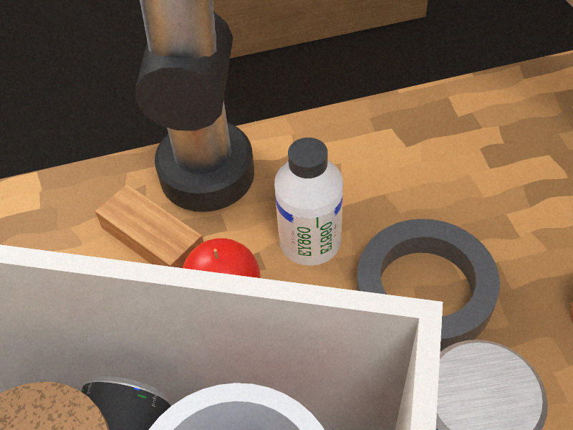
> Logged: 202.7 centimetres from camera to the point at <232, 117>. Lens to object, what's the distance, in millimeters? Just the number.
2027
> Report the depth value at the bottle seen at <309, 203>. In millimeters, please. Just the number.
641
